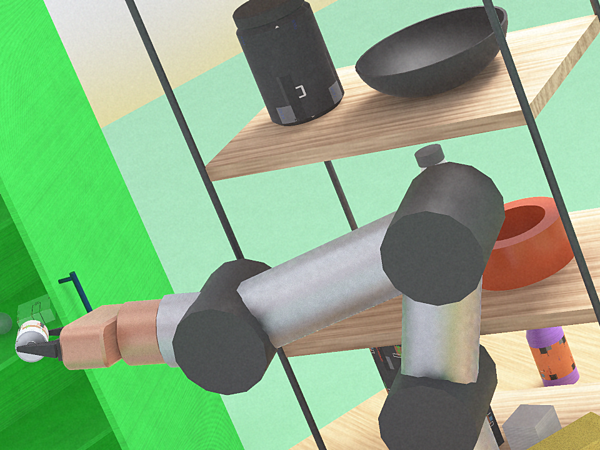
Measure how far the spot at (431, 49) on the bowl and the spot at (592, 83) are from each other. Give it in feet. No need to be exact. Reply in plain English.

The vector from the spot at (431, 49) on the bowl to the spot at (592, 83) has a length of 11 feet.

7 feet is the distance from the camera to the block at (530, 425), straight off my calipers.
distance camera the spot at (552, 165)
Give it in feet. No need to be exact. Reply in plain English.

The distance between the lens and the spot at (552, 165) is 16 feet.

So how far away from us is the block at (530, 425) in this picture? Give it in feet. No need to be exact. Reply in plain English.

The block at (530, 425) is at a depth of 7 feet.

